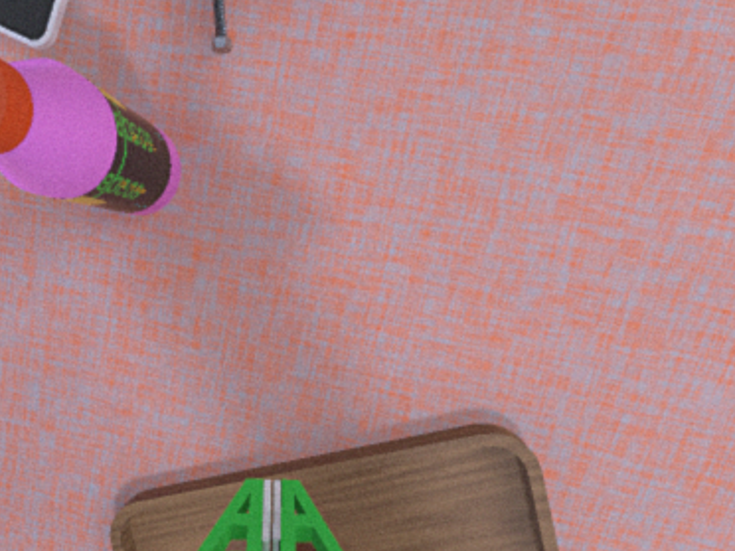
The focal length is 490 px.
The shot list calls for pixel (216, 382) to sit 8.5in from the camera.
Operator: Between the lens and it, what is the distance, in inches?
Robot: about 10.7in
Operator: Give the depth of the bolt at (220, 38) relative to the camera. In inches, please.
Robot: about 10.2in
